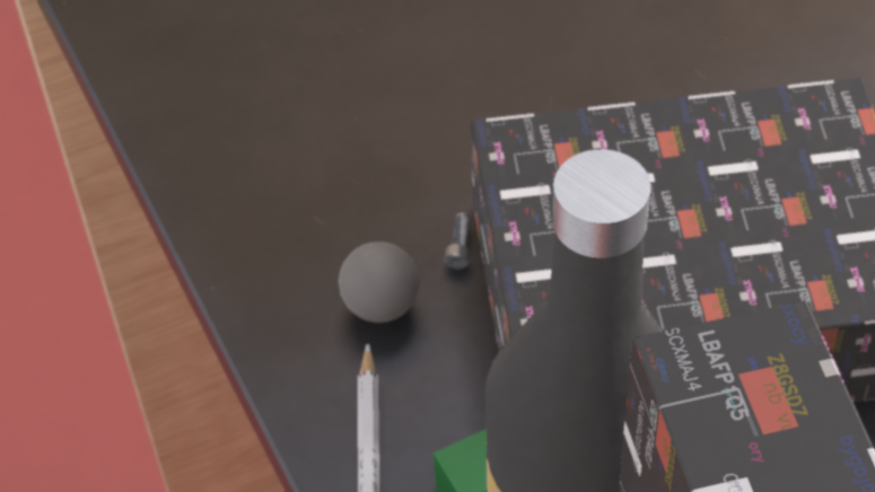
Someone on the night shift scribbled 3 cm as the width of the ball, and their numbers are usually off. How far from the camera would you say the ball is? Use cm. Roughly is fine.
87
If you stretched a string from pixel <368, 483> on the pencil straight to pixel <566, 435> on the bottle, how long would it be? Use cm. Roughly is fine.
23
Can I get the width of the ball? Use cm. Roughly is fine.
4
